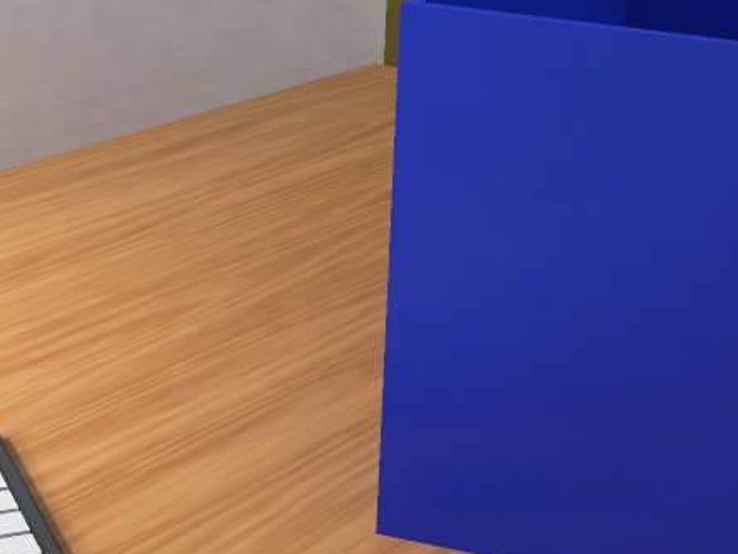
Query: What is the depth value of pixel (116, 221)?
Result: 108 cm
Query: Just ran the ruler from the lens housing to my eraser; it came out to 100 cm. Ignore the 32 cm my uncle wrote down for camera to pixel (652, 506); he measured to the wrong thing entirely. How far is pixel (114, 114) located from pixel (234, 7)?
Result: 14 cm
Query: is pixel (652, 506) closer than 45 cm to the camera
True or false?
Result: false
